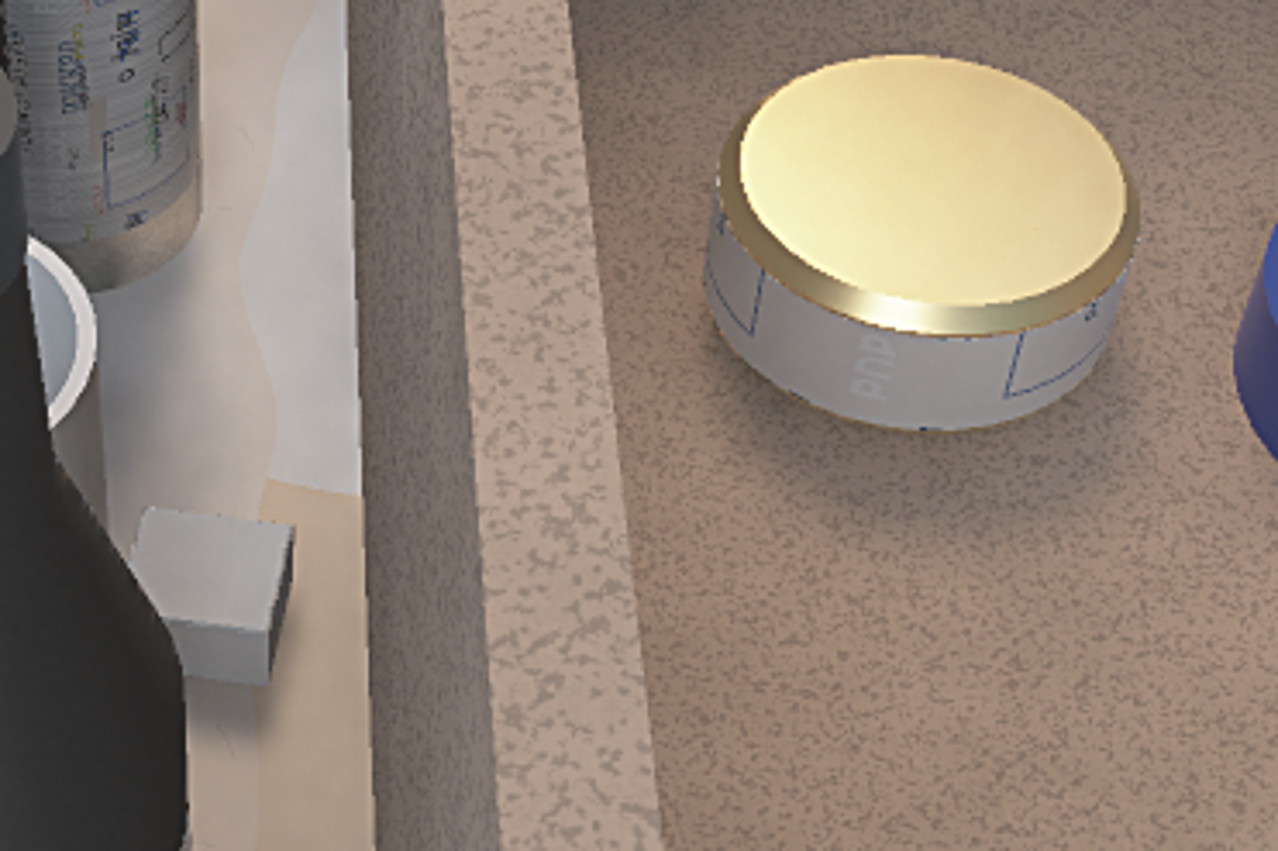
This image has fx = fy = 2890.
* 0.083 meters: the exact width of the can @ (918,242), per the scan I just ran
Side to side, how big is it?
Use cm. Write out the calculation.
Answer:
True span = 8.3 cm (your figure)
Answer: 8.3 cm
